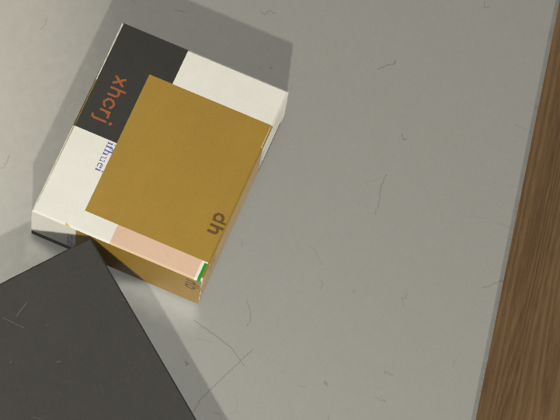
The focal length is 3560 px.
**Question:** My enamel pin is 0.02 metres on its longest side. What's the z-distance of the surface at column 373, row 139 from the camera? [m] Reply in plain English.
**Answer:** The camera is separated from the surface at column 373, row 139 by 1.49 metres.

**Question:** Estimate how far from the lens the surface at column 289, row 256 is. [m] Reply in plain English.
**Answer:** The depth of the surface at column 289, row 256 is 1.47 metres.

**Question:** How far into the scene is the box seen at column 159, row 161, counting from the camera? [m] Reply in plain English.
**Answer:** The range from the camera to the box seen at column 159, row 161 is 1.45 metres.

